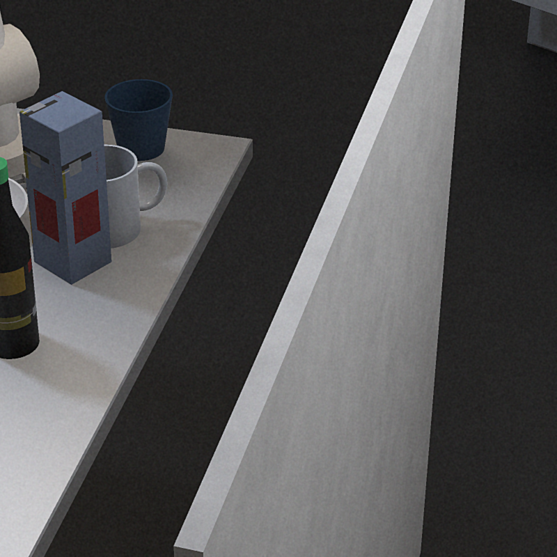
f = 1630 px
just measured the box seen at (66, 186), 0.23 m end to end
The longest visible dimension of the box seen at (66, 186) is 0.23 m.
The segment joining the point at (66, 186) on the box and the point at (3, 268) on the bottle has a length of 0.16 m.
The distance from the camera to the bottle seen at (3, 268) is 1.79 m.
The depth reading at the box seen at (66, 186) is 1.89 m.
